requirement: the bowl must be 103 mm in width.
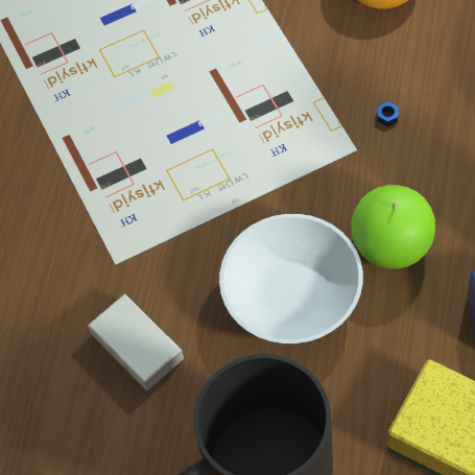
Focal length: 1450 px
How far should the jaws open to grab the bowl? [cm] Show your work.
Distance ≈ 105.9 cm
Endpoints: (219, 278), (362, 278)
Size in the image = 362 − 219 = 143 px
Real size = distance × size in the image / focal length = 105.9 × 143 / 1450 = 10.4 cm
